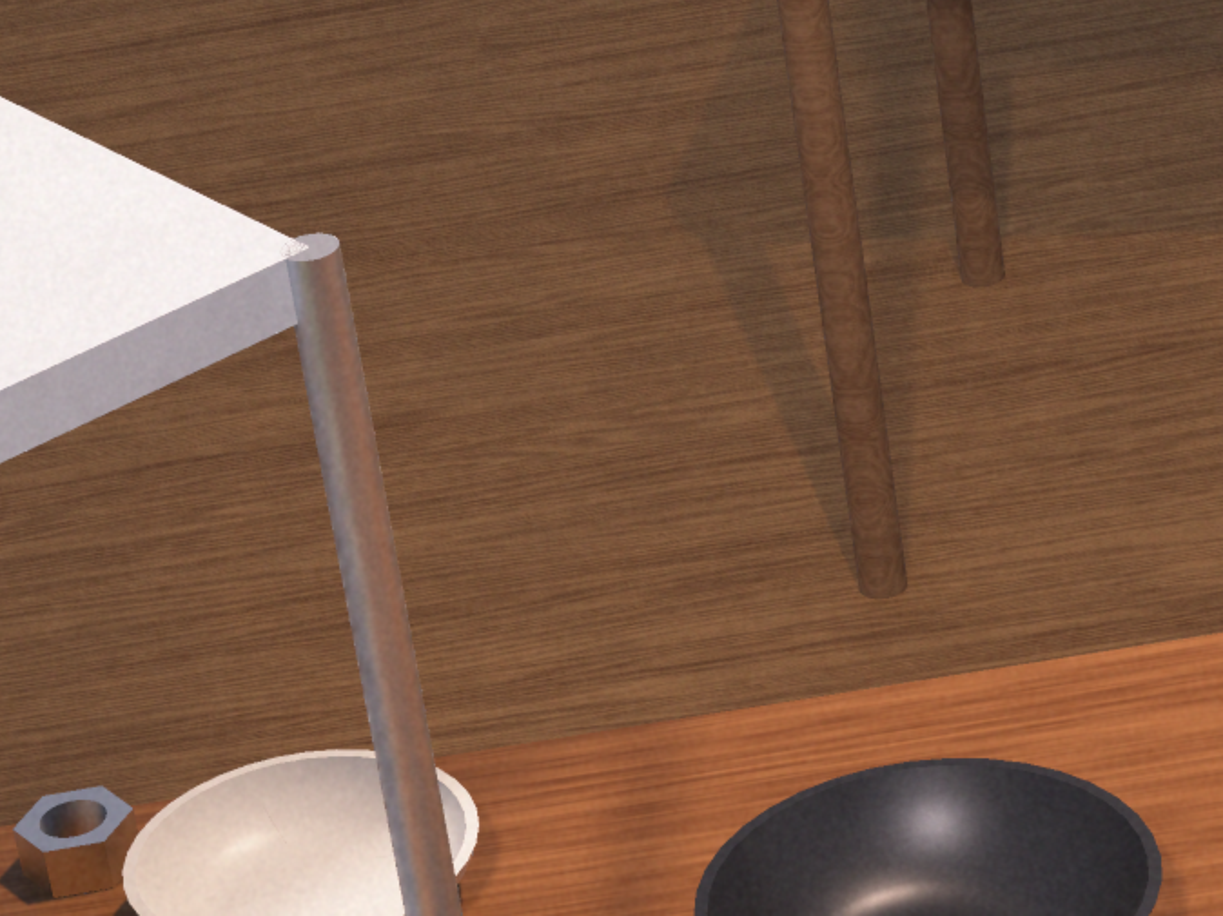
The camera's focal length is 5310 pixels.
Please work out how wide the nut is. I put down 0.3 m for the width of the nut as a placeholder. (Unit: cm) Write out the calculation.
Depth ≈ 128.3 cm
Opposite edges: (19, 852), (137, 831)
Span in pixels = √((137 − 19)² + (852 − 831)²) = 120 px
Actual span = depth × span in pixels / focal length = 128.3 × 120 / 5310 = 2.9 cm
